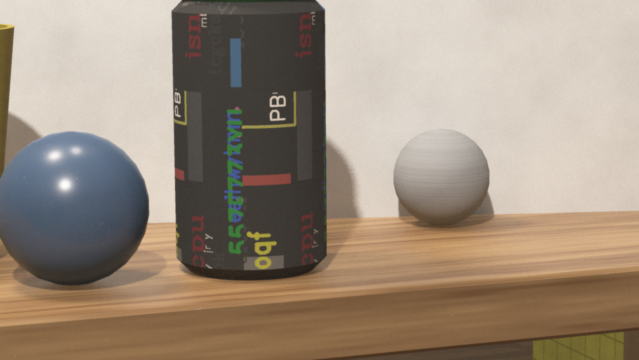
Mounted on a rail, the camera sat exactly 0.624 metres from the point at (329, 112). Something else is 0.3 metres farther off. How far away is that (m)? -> 0.924
